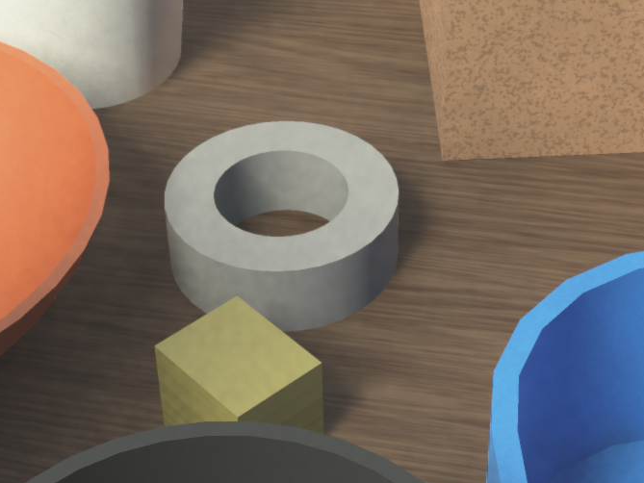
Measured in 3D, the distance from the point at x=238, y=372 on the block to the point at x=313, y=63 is 0.146 meters.
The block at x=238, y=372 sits 0.343 meters from the camera.
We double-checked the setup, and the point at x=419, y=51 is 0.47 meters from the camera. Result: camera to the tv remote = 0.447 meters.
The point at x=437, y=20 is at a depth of 0.43 meters.
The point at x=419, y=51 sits 0.47 meters from the camera.
